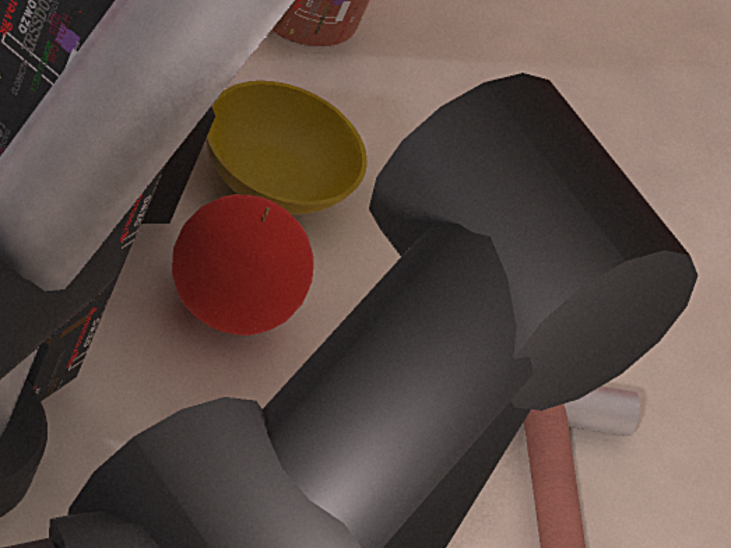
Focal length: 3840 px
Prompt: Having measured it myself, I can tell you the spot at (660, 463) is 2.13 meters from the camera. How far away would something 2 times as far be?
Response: 4.26 meters.

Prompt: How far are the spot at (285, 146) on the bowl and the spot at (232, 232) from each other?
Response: ~0.17 meters.

